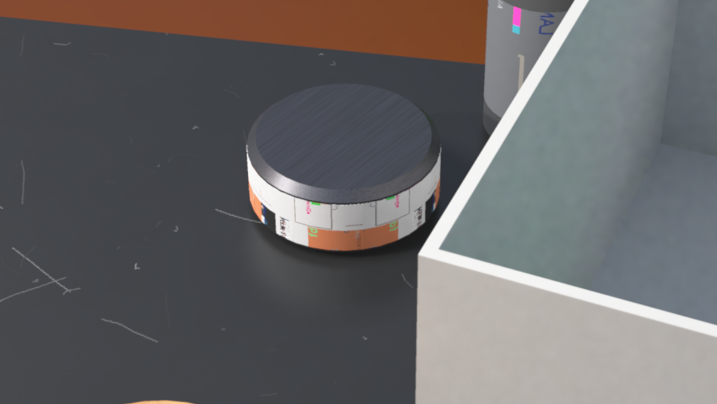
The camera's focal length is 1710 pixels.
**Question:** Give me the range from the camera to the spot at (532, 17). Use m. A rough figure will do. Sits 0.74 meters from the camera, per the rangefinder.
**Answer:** 0.74

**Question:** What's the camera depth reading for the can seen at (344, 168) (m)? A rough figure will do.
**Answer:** 0.72

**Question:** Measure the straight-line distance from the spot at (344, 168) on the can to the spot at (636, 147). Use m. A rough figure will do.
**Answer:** 0.13

